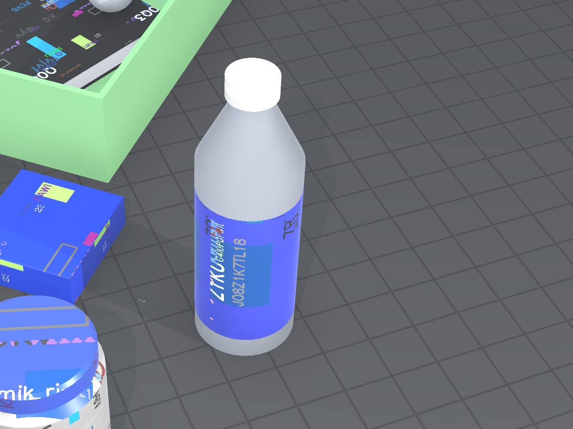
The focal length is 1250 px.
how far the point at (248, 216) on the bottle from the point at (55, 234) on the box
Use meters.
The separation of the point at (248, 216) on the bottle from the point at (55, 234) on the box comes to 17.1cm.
0.171 meters
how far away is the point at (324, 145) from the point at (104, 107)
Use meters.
0.173 meters
